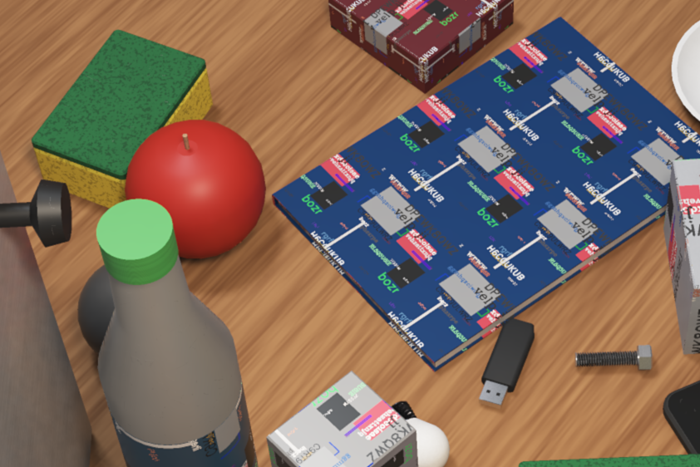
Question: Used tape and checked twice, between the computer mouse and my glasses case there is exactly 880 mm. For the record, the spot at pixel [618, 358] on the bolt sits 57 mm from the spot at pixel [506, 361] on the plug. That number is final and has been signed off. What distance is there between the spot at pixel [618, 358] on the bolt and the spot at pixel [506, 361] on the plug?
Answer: Using the given value, 57 mm.

